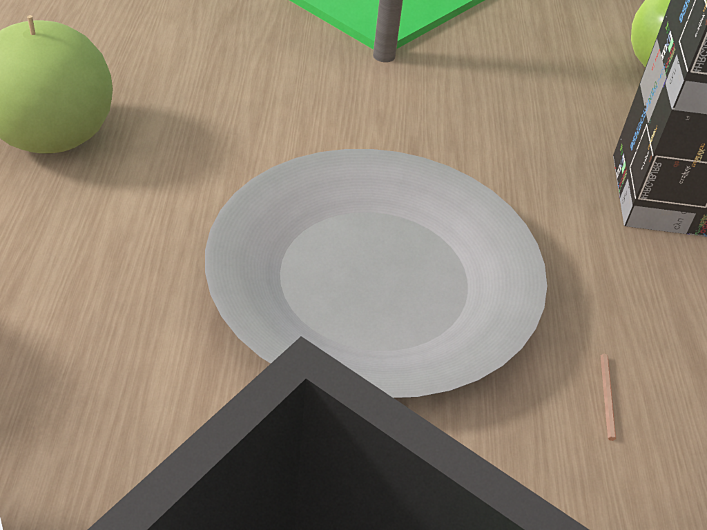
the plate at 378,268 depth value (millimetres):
464
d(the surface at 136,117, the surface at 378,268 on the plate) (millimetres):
182
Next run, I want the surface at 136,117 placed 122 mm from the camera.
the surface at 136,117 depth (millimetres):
538
